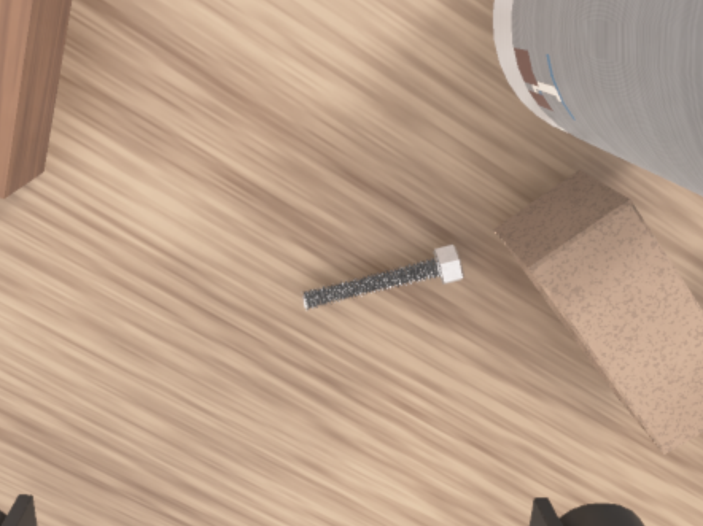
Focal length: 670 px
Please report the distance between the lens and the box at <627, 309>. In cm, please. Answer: 16.5cm
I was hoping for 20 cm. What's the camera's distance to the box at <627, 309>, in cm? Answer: 16.5cm
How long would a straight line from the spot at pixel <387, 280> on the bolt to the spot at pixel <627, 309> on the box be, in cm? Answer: 5.9cm
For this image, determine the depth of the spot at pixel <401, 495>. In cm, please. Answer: 21.8cm
